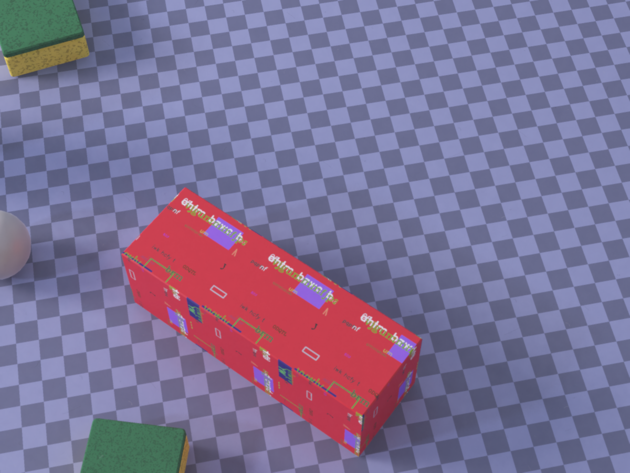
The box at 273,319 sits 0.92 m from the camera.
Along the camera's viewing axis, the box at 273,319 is 0.92 m out.
